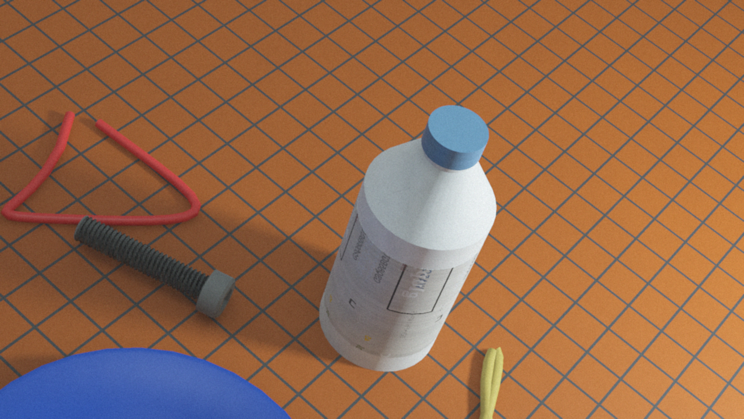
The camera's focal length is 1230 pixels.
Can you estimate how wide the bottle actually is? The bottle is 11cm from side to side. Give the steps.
Physical size: about 11.0 cm, as given
So the width is 11.0 cm.
